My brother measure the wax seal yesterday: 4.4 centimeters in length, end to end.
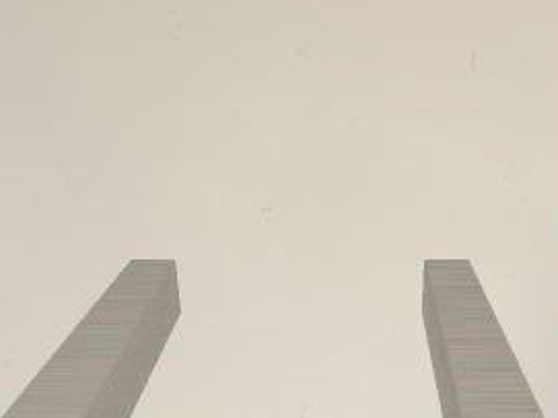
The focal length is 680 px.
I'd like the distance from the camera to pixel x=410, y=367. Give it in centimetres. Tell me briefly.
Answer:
The camera is 28.7 centimeters from pixel x=410, y=367.
